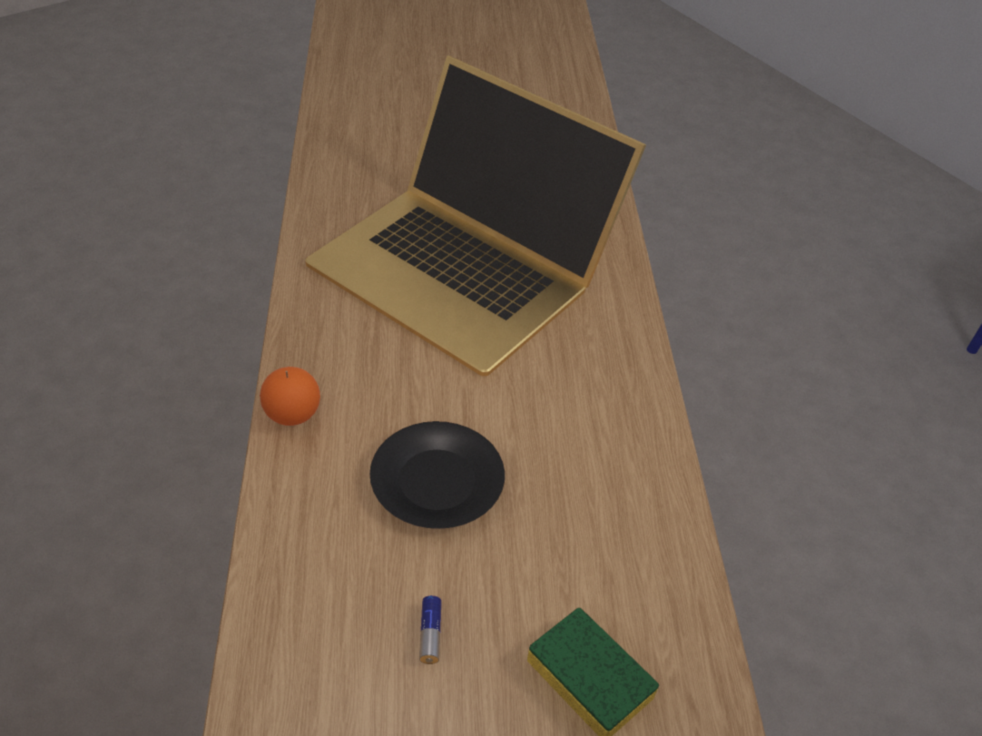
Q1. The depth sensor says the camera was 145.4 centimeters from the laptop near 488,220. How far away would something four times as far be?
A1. That comes to 581.6 centimeters.

